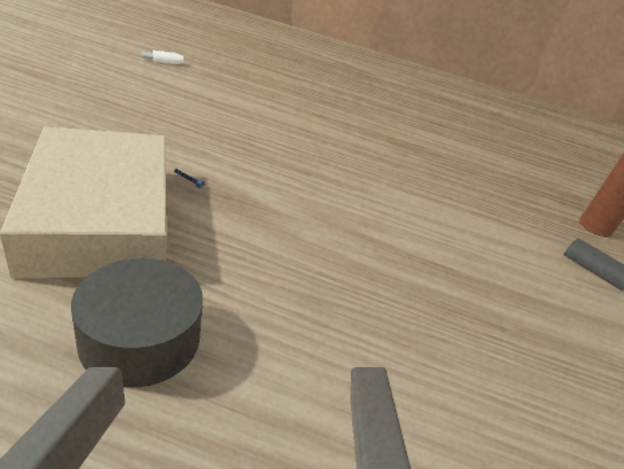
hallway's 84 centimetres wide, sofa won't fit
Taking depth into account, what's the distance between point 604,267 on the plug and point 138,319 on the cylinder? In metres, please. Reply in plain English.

Between point 604,267 on the plug and point 138,319 on the cylinder, the distance is 0.286 metres.

